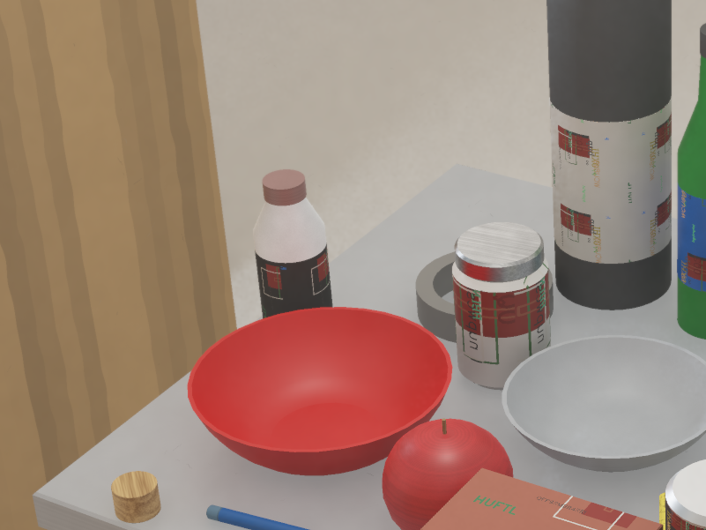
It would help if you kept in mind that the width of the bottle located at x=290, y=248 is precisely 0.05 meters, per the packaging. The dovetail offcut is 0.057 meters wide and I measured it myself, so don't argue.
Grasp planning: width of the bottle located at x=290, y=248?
0.05 meters.
